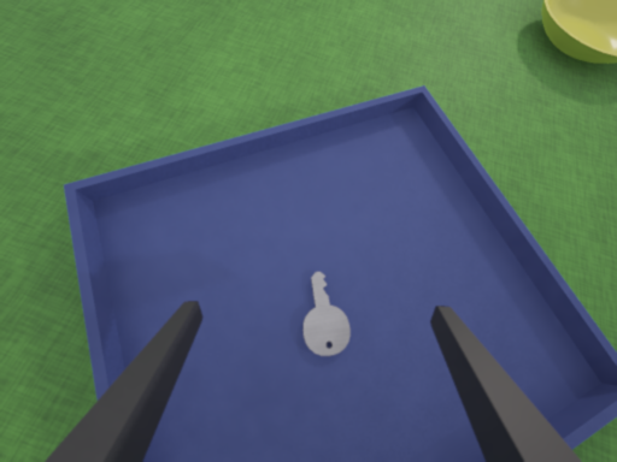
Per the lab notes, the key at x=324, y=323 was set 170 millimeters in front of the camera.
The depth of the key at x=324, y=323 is 170 millimeters.
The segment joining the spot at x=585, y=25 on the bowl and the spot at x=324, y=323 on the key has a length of 469 millimeters.
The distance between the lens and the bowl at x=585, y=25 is 313 millimeters.
